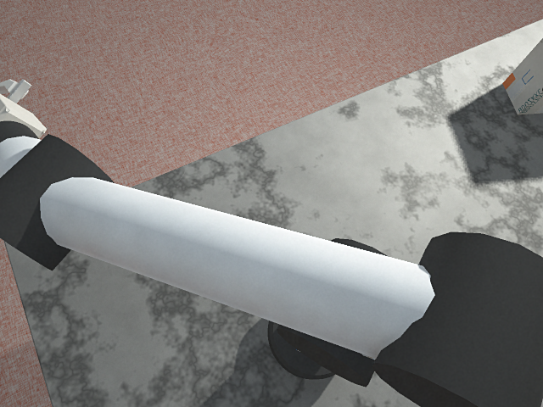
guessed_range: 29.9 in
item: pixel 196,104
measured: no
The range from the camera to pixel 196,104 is 67.2 in.
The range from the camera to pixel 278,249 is 9 in.
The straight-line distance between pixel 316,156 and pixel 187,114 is 48.8 in.
